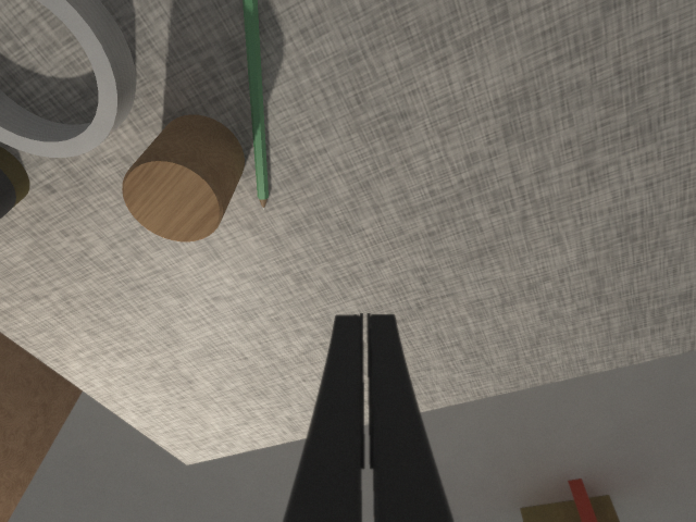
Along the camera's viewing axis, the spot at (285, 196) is 11 inches out.
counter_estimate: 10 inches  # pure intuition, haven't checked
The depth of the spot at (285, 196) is 11 inches.
